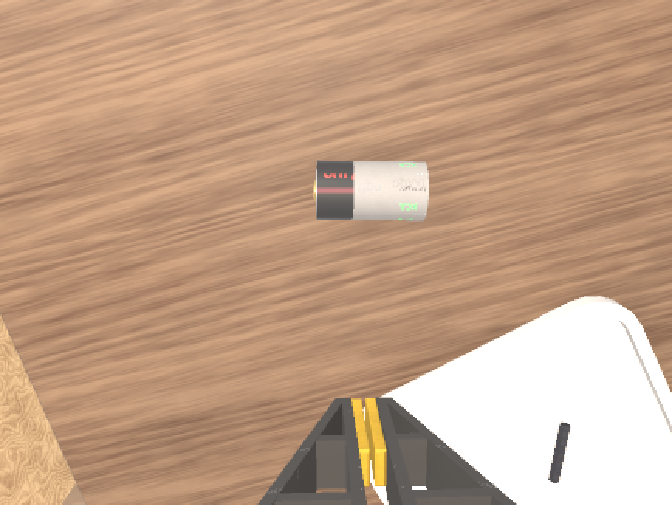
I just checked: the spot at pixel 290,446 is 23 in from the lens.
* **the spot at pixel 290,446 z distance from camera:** 23 in
